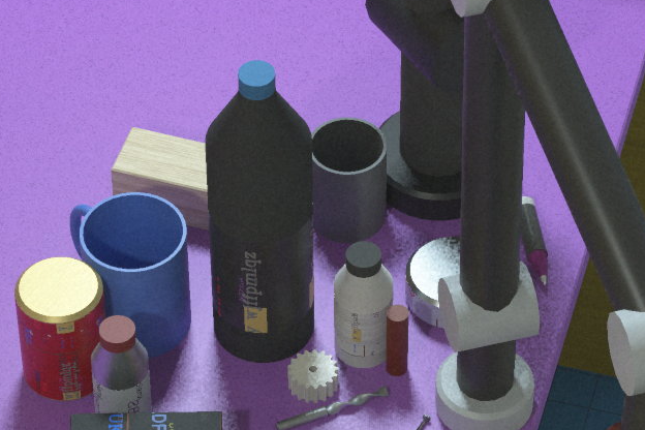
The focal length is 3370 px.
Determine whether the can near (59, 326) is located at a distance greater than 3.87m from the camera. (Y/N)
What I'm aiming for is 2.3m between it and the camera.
N.

